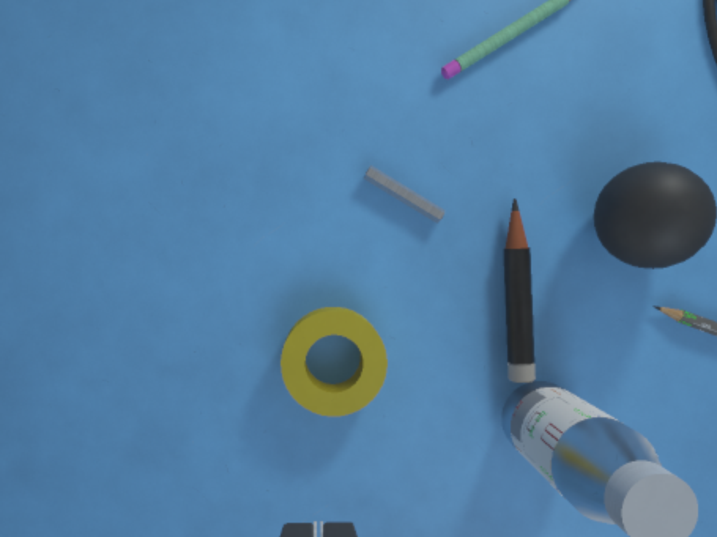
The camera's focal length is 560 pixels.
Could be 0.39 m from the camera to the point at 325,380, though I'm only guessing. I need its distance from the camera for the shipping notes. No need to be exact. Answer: Roughly 0.33 m.
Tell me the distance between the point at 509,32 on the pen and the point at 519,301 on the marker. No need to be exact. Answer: Roughly 0.15 m.
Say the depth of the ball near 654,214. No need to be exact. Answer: Roughly 0.28 m.
